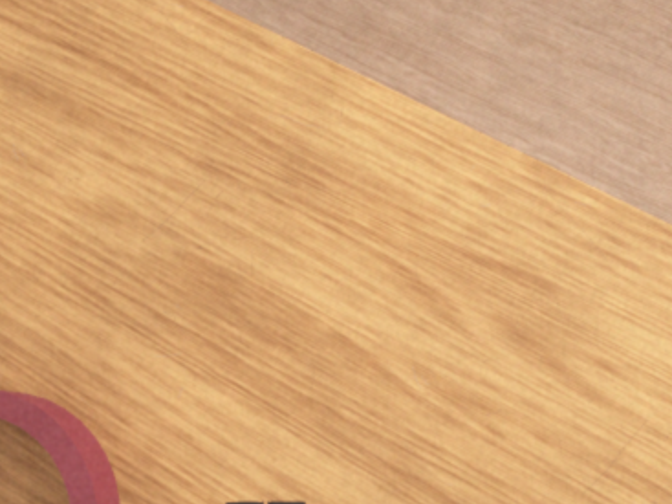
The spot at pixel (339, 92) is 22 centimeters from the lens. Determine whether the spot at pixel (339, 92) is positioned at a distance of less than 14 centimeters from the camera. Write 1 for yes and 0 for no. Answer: 0
